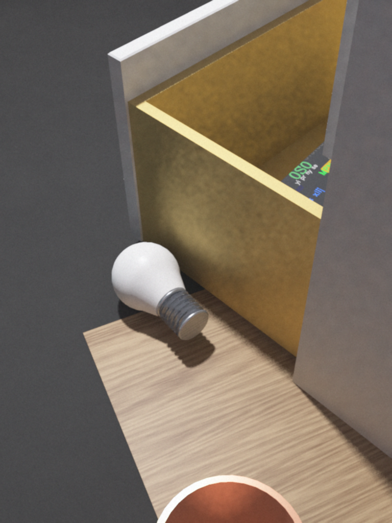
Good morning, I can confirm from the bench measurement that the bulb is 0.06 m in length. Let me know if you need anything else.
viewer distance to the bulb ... 0.343 m
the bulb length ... 0.06 m
